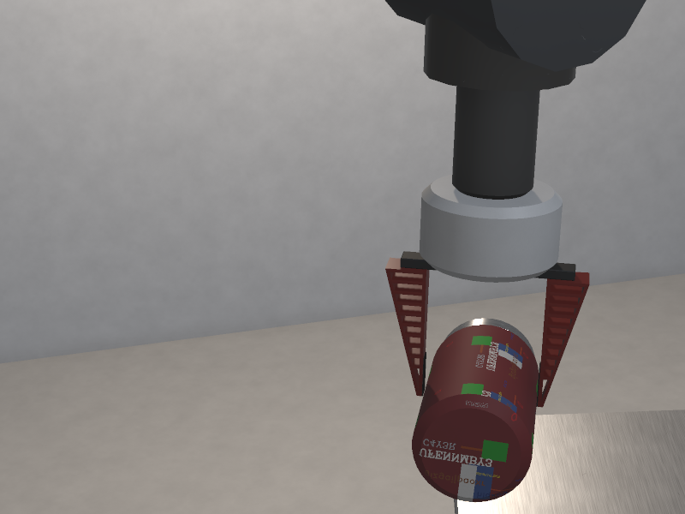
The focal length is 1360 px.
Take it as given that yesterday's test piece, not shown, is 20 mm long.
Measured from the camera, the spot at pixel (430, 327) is 3437 mm away.
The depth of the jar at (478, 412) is 761 mm.
